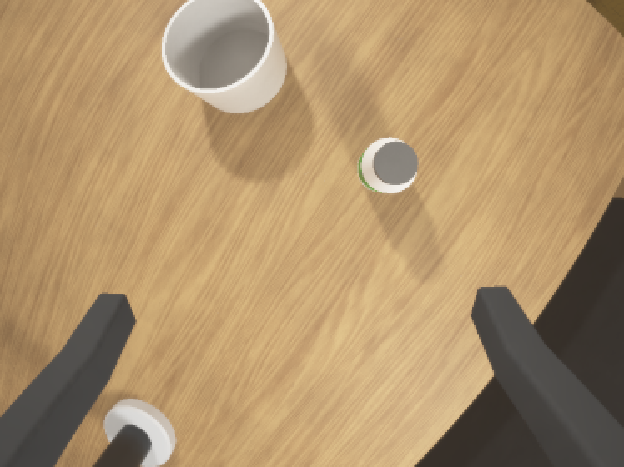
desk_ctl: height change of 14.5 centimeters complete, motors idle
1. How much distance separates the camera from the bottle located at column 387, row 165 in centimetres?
I'd estimate 26.3 centimeters.
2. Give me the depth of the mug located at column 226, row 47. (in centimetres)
Maybe 35.5 centimeters.
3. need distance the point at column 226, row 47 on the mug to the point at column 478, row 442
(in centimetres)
approx 82 centimeters
